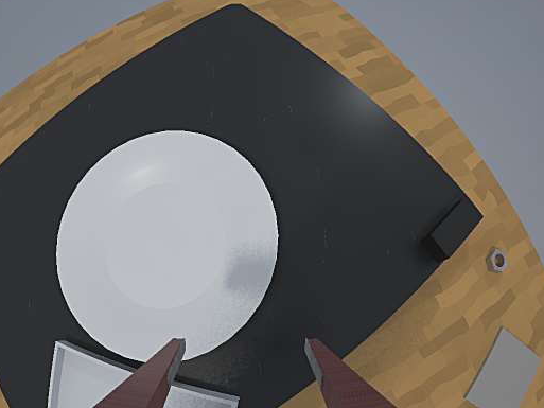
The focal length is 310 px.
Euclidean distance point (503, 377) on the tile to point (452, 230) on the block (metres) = 0.153
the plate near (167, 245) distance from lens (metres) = 0.248
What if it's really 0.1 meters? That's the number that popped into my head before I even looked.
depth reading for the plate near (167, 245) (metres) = 0.248
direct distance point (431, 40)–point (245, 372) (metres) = 1.937
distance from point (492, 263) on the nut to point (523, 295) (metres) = 0.059
